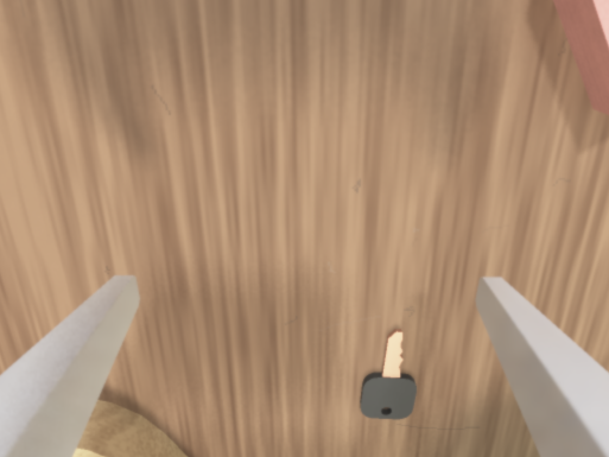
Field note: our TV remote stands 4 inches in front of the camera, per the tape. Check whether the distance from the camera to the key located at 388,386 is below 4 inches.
No
